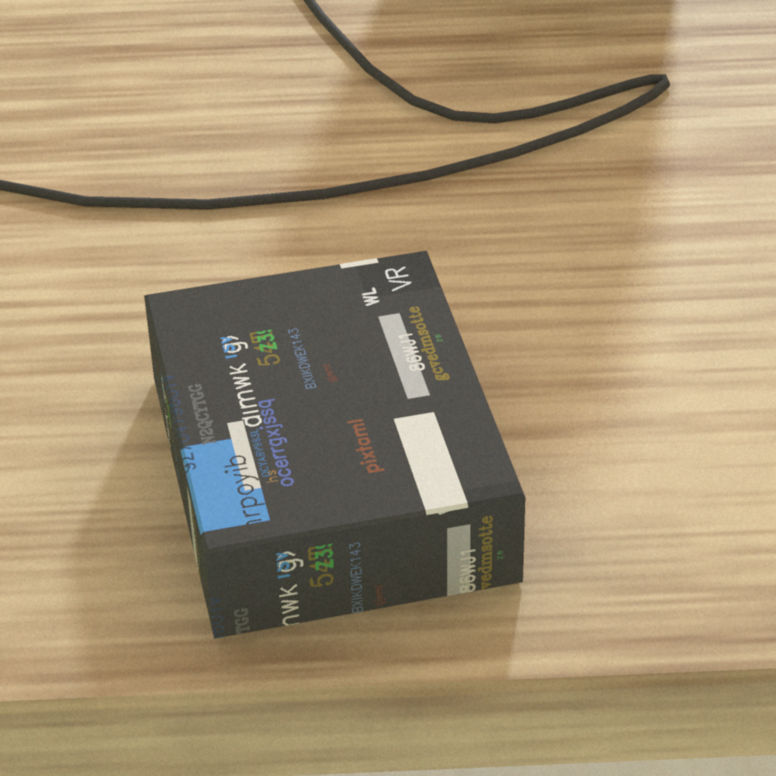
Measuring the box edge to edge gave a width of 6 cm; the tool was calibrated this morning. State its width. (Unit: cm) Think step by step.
Physical size ≈ 6.0 cm (given)
There's nothing to calculate: the width is 6.0 cm.
